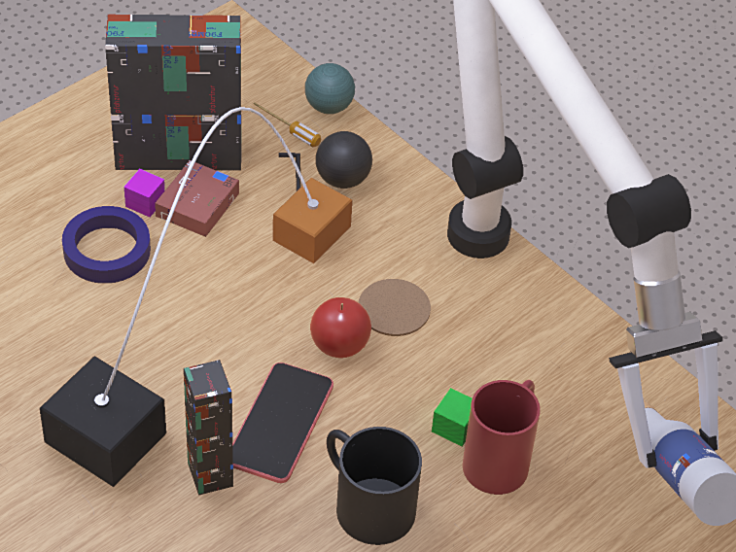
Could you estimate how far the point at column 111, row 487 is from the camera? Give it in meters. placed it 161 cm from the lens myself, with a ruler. 1.61
